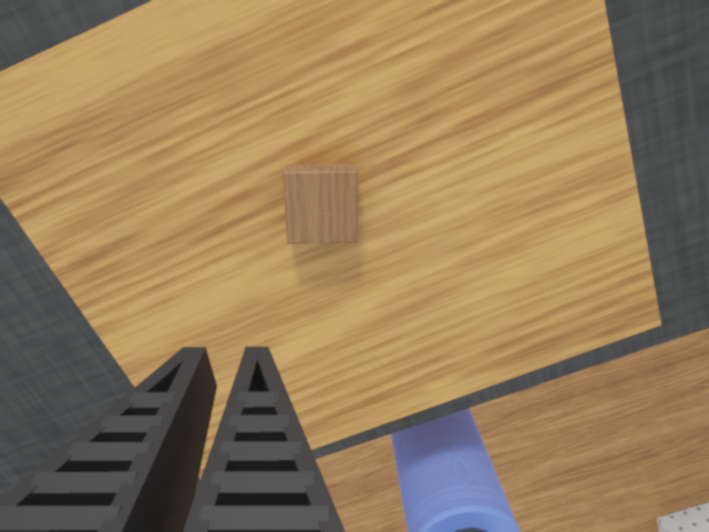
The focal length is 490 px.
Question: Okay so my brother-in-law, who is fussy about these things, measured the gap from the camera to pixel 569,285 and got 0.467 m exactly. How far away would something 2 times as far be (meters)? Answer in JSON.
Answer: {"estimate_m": 0.934}

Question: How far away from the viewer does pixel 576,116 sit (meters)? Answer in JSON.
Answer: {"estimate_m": 0.408}

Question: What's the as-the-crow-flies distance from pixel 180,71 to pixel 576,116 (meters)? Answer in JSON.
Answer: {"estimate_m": 0.319}

